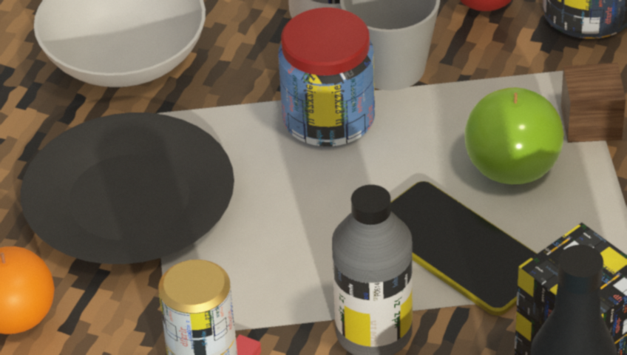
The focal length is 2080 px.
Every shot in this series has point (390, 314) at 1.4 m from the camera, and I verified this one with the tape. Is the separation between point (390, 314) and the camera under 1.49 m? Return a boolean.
true
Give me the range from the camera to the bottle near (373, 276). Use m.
1.37 m
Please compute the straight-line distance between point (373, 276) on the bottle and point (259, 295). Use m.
0.13 m
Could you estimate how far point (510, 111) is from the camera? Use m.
1.5 m
